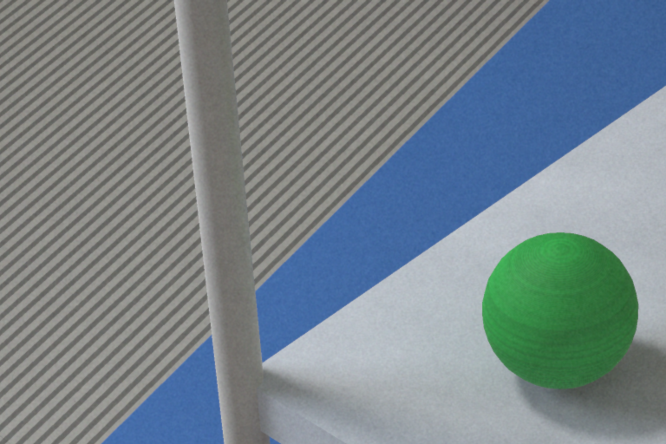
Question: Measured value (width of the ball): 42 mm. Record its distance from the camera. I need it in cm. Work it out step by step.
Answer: Physical size = 4.2 cm (your figure)
Edge pixels: (482, 310), (637, 310)
Size in pixels = 637 − 482 = 155 px
Focal length ≈ 2510 px
Depth = focal length × physical size ÷ size in pixels = 2510 × 4.2 ÷ 155 = 68.0 cm
